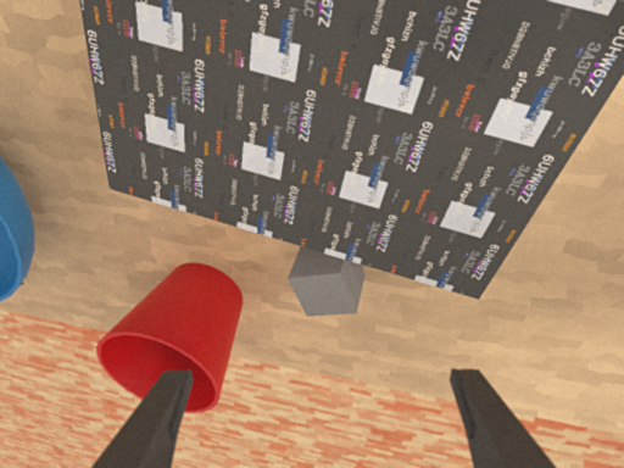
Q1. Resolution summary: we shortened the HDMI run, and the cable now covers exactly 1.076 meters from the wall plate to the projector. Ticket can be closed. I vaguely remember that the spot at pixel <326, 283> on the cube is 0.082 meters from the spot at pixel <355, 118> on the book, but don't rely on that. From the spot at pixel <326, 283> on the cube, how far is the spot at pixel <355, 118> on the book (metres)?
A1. It's about 0.108 meters.

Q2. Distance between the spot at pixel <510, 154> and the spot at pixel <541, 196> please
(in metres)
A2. It comes to 0.028 meters.

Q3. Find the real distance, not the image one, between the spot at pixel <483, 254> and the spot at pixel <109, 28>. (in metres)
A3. The distance is about 0.215 meters.

